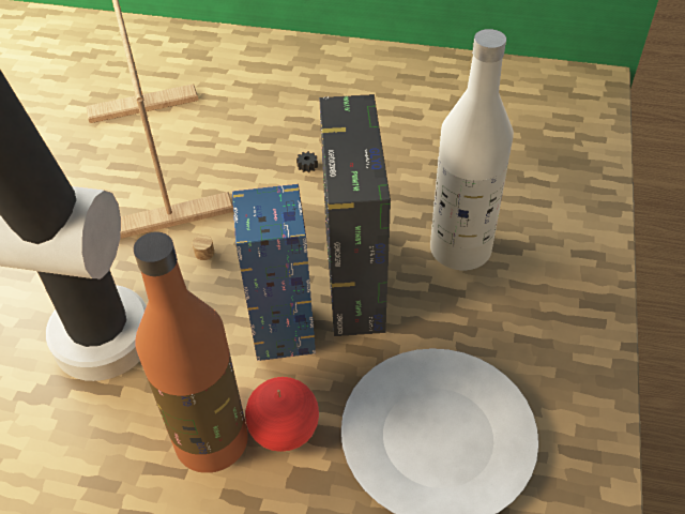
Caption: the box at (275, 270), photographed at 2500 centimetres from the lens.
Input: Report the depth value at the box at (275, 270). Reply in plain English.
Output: It looks closer to 77.5 centimetres, so I'd double-check that 2500 centimetres.
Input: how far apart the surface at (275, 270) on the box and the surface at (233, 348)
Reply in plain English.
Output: Roughly 16.5 centimetres in a straight line.
